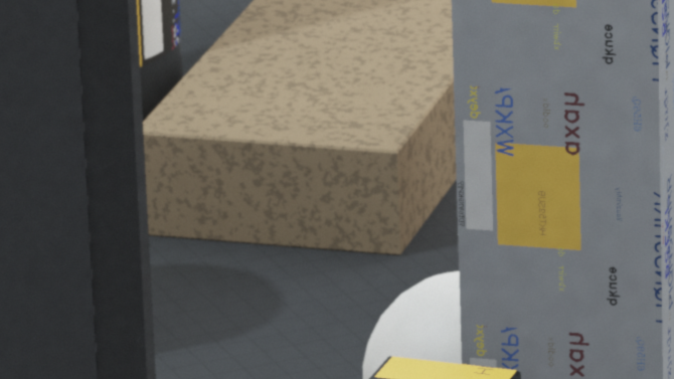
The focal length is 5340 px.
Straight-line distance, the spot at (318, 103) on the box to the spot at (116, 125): 38 inches.
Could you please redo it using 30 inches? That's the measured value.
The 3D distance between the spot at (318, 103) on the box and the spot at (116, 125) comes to 30 inches.
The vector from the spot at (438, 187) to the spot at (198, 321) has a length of 4 inches.
